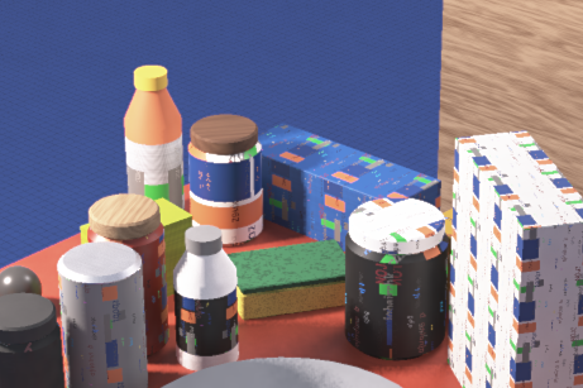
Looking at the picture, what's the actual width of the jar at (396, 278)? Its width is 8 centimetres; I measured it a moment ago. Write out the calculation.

Physical size: about 8.0 cm (your figure)
There's nothing to calculate: the width is 8.0 cm.
